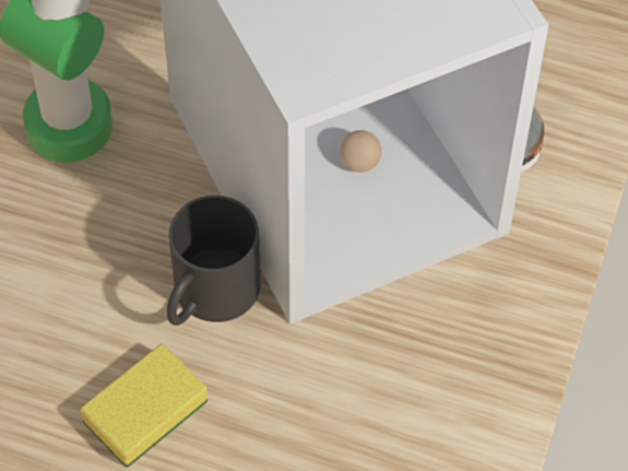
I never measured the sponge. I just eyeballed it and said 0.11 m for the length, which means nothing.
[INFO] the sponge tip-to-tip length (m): 0.1
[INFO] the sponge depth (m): 1.58
